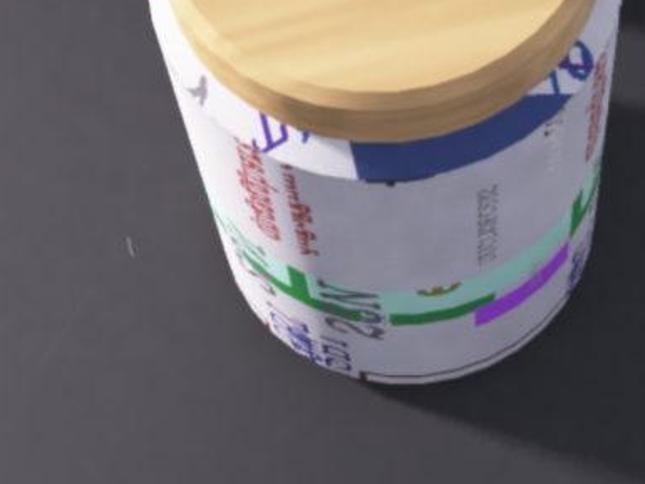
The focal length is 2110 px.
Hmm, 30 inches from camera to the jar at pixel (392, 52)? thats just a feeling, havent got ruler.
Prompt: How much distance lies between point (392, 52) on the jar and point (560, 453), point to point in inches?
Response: 5.1 inches

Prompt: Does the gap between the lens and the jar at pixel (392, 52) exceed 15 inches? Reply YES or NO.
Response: NO

